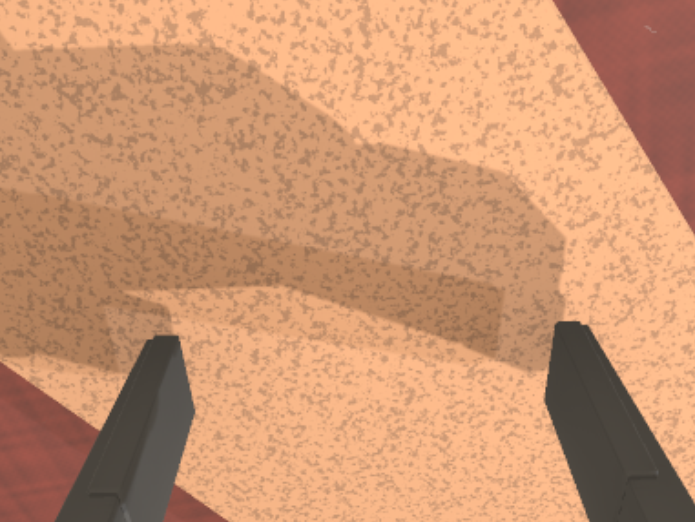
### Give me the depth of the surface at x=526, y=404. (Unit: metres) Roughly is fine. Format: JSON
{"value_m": 0.17}

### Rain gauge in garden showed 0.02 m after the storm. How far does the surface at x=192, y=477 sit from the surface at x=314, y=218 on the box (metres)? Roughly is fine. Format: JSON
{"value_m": 0.09}

